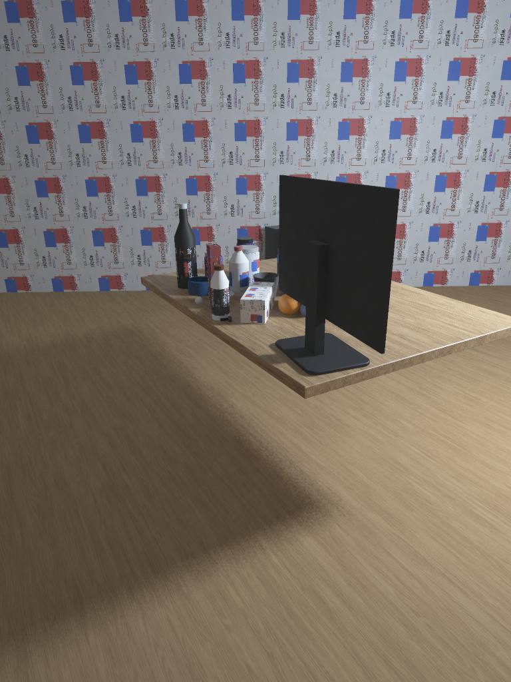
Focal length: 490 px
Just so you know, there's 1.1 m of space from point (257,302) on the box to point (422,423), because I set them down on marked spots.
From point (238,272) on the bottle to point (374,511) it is 0.9 m.
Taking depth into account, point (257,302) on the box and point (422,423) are 1.1 m apart.
